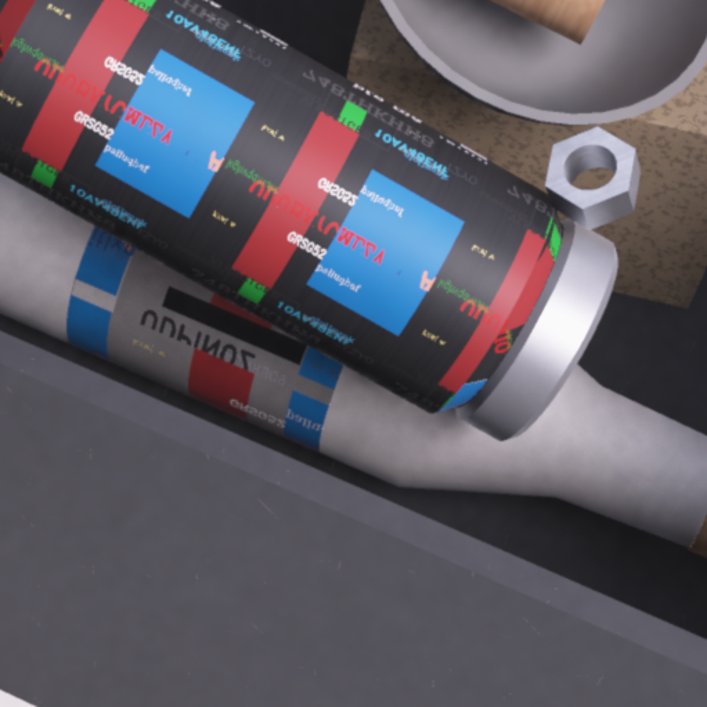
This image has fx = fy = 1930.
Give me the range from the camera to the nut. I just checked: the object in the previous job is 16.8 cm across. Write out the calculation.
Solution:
Real size ~ 2.1 cm
Endpoints: (549, 196), (636, 160)
Apparent size = sqrt((636 - 549)**2 + (196 - 160)**2) = 94 px
Depth = focal length * real size / apparent size = 1930 * 2.1 / 94 = 43.1 cm
